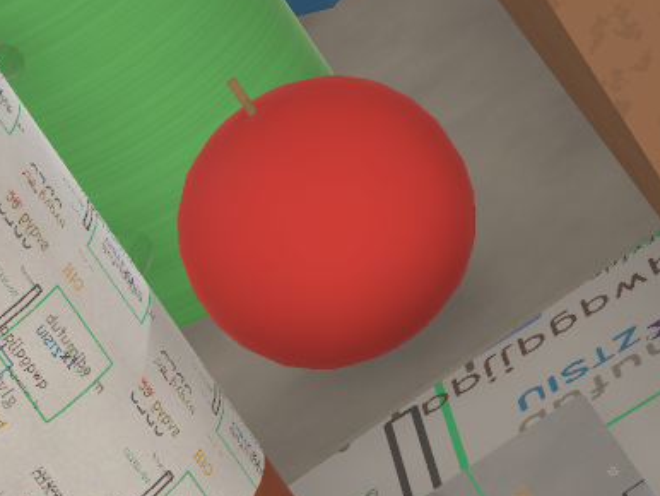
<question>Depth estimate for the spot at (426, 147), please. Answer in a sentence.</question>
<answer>It's about 114 cm away.</answer>
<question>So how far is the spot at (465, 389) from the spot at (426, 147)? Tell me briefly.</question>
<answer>Somewhere around 6 cm.</answer>
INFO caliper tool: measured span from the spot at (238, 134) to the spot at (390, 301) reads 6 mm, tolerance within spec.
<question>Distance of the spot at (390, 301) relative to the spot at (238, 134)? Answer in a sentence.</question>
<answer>About 6 cm, going by the photo. Is 6 mm a typo?</answer>
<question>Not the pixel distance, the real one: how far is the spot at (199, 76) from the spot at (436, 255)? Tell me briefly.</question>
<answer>About 12 cm, straight-line.</answer>
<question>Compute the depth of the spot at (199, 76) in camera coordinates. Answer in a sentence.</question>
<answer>Its depth is about 123 cm.</answer>
